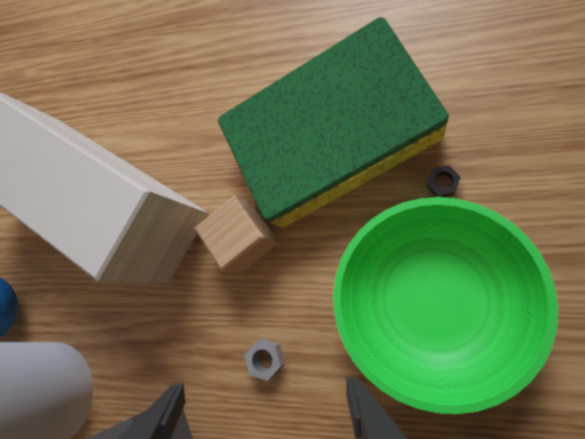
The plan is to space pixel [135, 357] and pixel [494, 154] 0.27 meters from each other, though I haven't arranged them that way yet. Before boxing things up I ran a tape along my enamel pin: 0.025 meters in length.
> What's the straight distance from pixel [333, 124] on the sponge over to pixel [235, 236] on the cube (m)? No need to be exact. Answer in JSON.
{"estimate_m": 0.07}
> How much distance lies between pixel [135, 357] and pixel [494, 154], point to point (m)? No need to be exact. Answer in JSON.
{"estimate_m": 0.21}
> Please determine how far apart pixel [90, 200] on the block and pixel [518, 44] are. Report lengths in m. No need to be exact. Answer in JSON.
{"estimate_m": 0.21}
